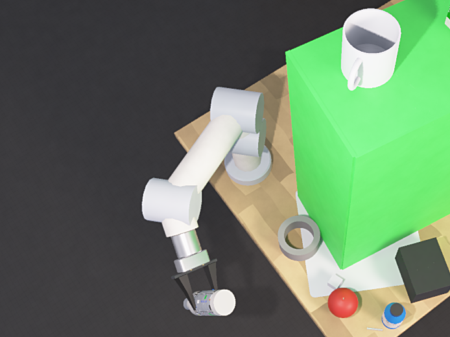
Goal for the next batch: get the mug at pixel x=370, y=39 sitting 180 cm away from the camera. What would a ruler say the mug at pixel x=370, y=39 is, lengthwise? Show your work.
Distance ≈ 95.0 cm
Opposite edges: (368, 87), (372, 9)
Apparent size = √((372 − 368)² + (87 − 9)²) = 78 px
Focal length ≈ 580 px
Real size = distance × apparent size ÷ focal length = 95.0 × 78 ÷ 580 = 12.8 cm
